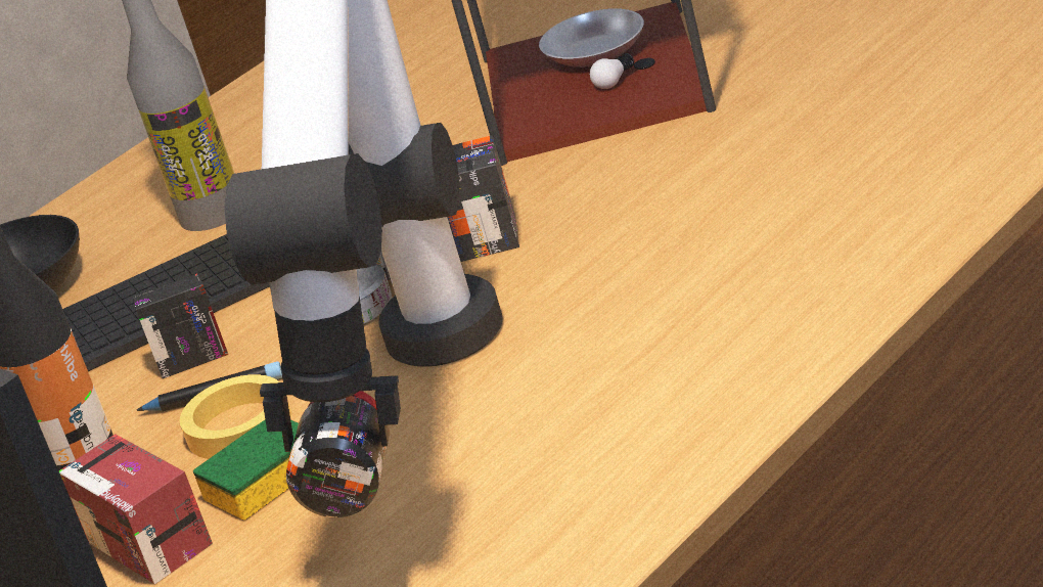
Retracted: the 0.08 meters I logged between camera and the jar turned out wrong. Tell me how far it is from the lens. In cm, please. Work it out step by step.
Real span ≈ 7.1 cm
Edges: (293, 443), (383, 461)
Span in the image = √((383 − 293)² + (461 − 443)²) = 92 px
Focal length ≈ 2260 px
Distance = focal length × real span / span in the image = 2260 × 7.1 / 92 = 174.4 cm
